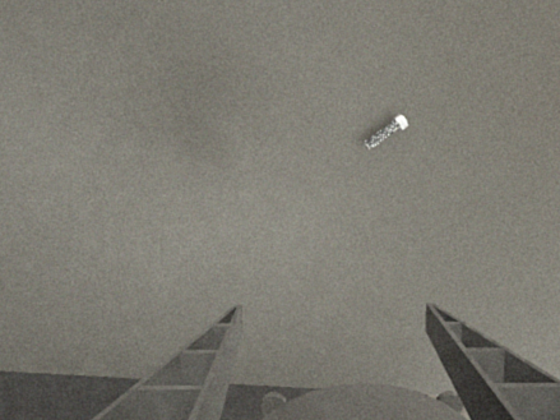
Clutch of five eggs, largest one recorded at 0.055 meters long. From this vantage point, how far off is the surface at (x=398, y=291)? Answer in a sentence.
That's 0.301 meters.

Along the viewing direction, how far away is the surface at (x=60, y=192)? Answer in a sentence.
The surface at (x=60, y=192) sits about 0.203 meters away.

